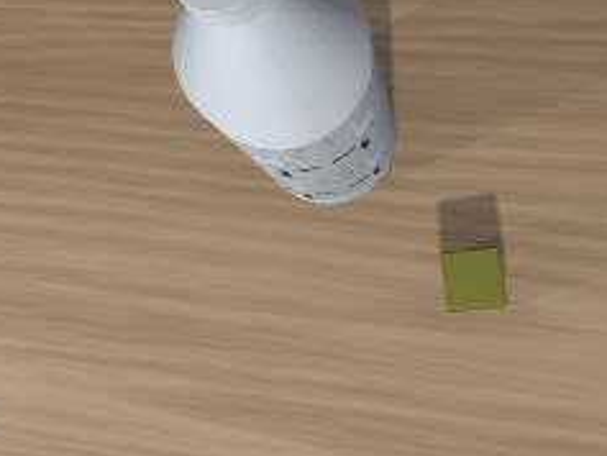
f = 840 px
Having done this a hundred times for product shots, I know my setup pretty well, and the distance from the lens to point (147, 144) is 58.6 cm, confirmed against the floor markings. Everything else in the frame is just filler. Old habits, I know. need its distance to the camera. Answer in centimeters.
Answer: 58.6 centimeters.
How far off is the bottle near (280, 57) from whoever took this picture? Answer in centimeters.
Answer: Roughly 33 centimeters.
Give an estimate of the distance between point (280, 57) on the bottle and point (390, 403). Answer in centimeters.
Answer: Roughly 27.8 centimeters.
